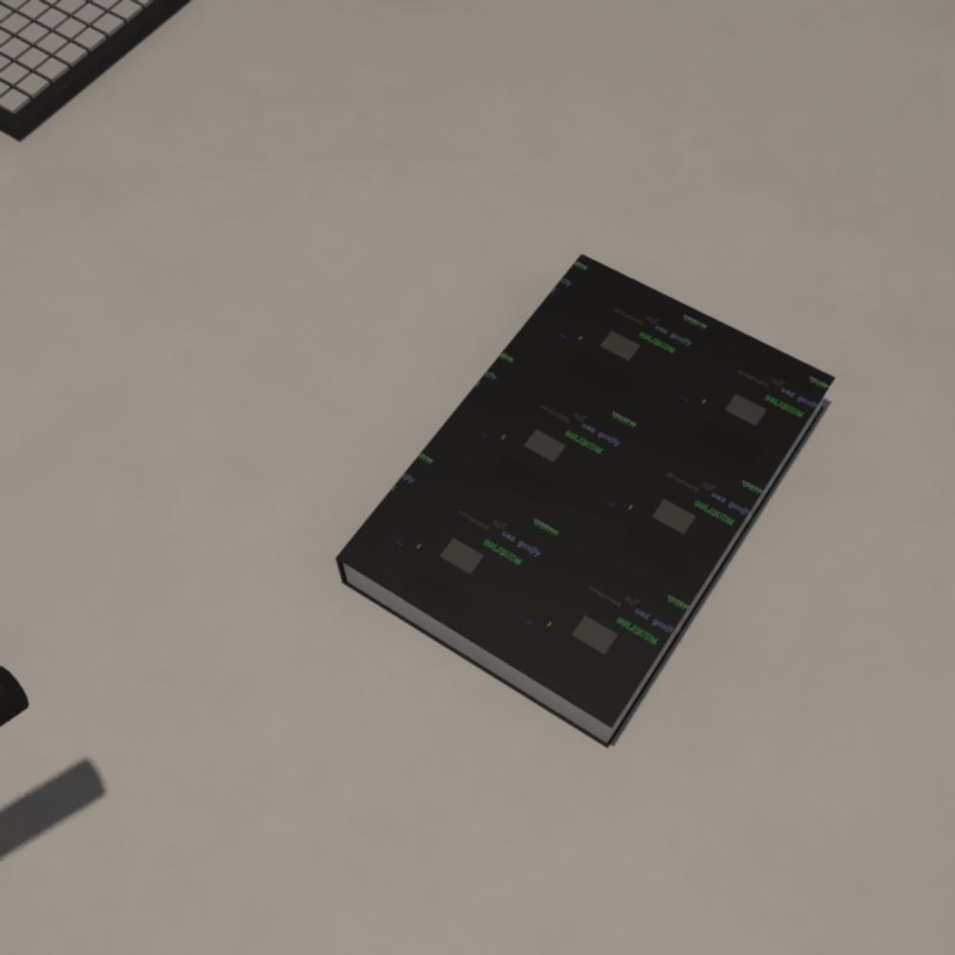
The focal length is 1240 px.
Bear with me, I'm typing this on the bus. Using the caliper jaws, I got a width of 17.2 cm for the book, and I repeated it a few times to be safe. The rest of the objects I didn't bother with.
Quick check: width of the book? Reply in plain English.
17.2 cm wide.
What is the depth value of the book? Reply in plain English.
The depth is 67.4 cm.
